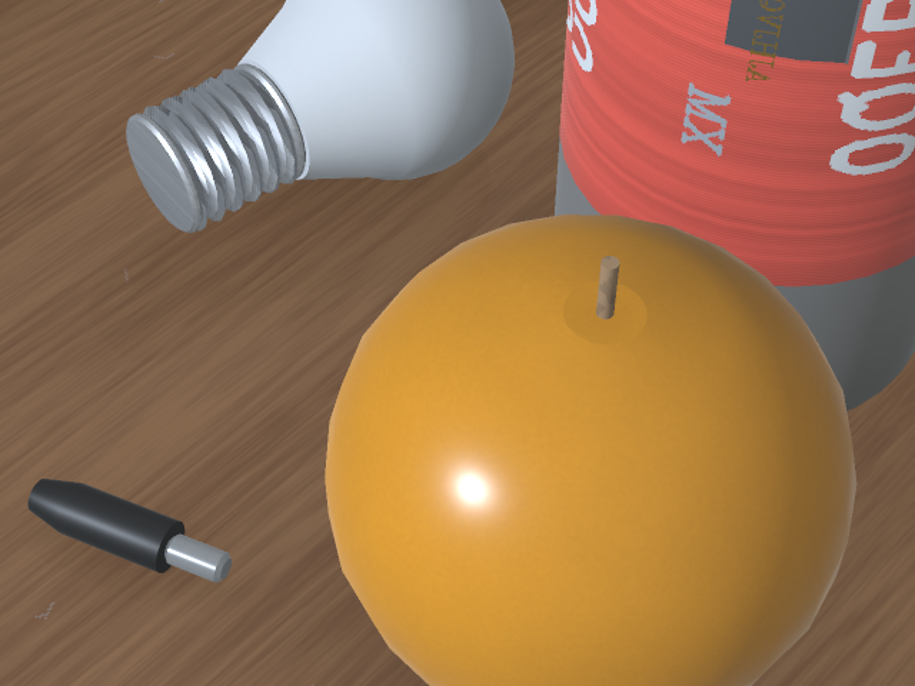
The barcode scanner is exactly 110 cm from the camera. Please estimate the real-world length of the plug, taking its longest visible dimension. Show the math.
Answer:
Distance ≈ 28.9 cm
Edges: (32, 492), (229, 570)
Size in pixels = √((229 - 32)² + (570 - 492)²) = 212 px
Focal length ≈ 1670 px
Actual size = distance × size in pixels / focal length = 28.9 × 212 / 1670 = 3.7 cm
